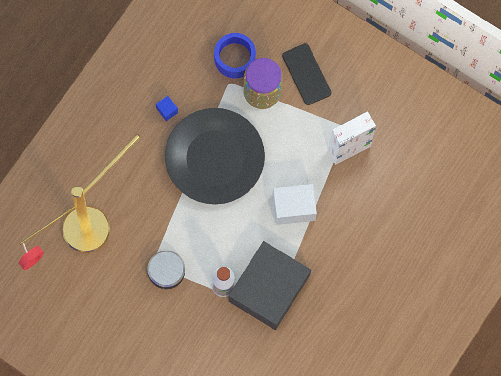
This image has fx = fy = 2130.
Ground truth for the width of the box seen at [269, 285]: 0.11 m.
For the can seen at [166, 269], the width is 0.07 m.
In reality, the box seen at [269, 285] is 0.11 m wide.
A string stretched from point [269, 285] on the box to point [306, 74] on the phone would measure 0.45 m.
